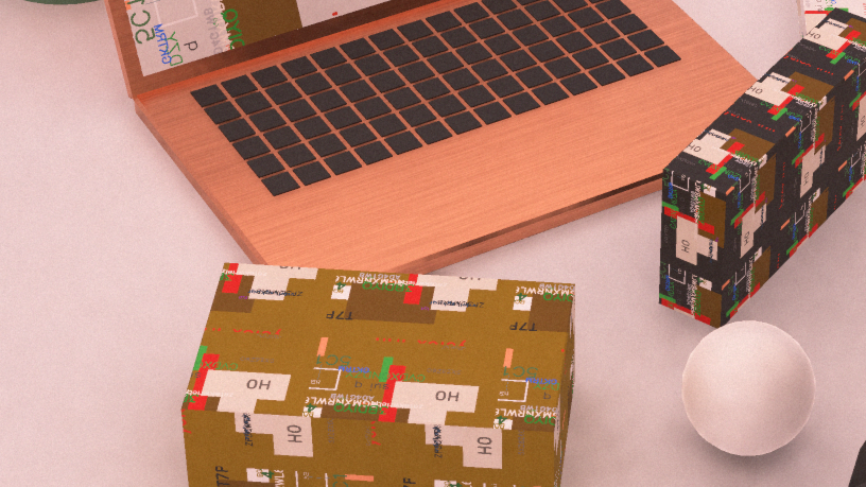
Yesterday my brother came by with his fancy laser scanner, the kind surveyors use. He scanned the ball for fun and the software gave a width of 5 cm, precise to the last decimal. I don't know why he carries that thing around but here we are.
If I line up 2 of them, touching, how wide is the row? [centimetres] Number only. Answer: 10
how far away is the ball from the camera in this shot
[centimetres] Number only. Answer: 110
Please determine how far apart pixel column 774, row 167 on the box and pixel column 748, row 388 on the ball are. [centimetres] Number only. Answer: 12
